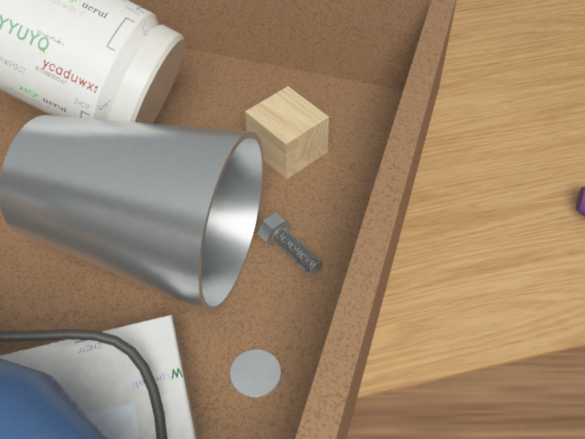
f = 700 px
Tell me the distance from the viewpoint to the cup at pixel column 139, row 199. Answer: 30.3 cm.
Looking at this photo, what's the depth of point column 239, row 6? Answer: Depth: 44.9 cm.
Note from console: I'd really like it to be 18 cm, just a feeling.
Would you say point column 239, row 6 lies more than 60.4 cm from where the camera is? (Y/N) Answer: N
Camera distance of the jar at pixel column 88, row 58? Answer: It's 34.6 cm away.
